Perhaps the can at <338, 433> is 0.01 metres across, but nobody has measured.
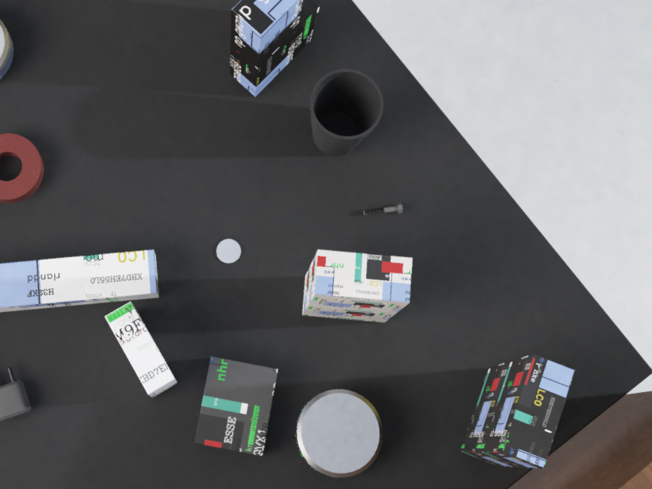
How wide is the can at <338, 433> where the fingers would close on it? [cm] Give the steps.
Depth ≈ 112.6 cm
Edges: (295, 433), (382, 433)
Apparent span = 382 - 295 = 87 px
Focal length ≈ 1150 px
Real span = depth · apparent span / focal length = 112.6 · 87 / 1150 = 8.5 cm
